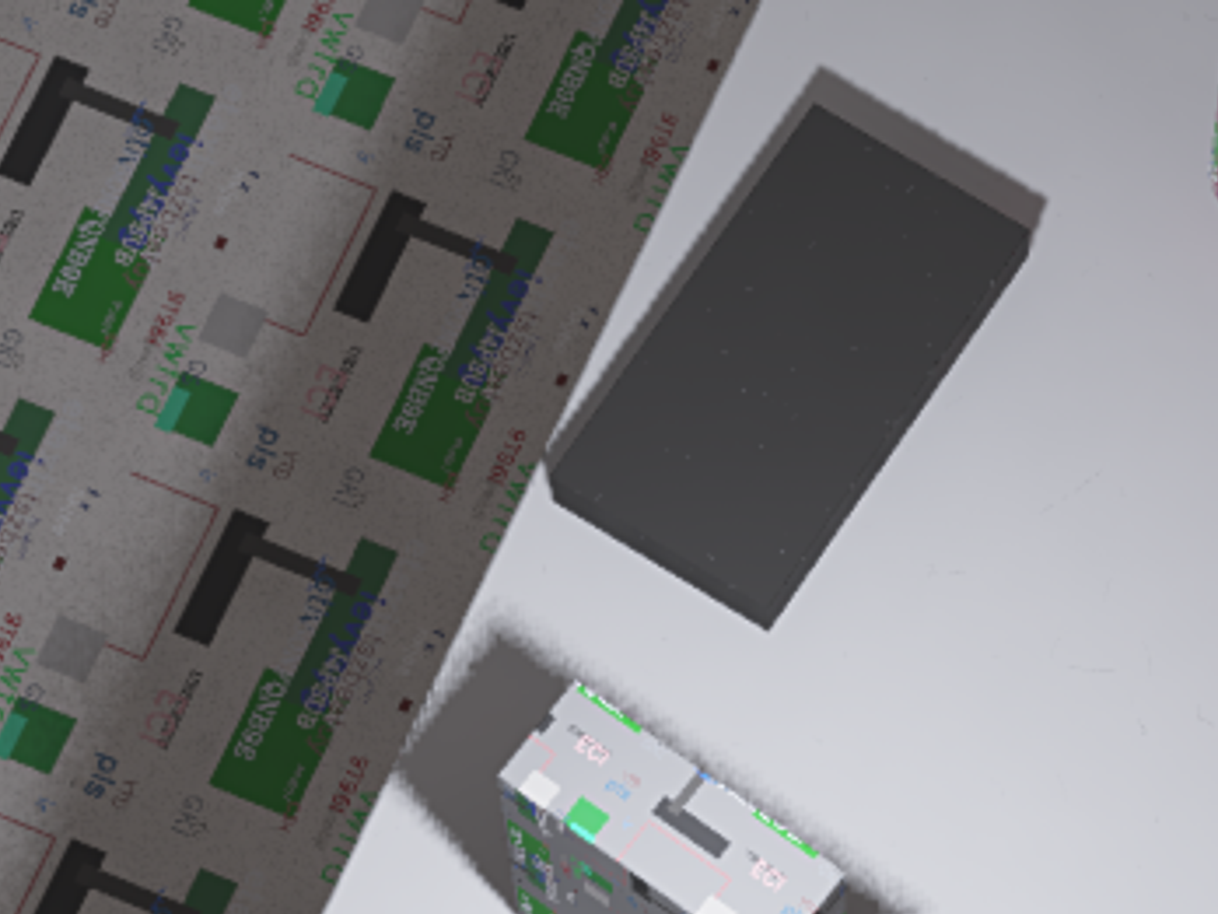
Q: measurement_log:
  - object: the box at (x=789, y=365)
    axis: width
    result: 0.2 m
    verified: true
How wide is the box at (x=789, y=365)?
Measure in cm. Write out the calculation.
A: True size ≈ 20.0 cm, as given
No estimate is needed, so the answer is 20.0 cm.
